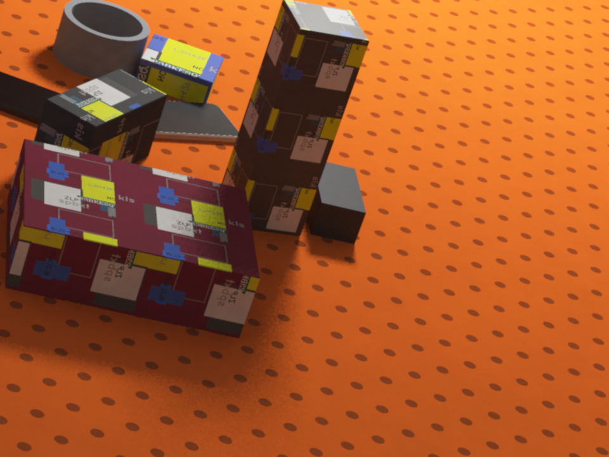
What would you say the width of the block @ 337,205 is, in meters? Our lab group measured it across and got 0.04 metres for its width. 0.04
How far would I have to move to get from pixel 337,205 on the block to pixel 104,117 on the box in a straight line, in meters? 0.19
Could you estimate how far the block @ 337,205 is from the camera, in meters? 1.71
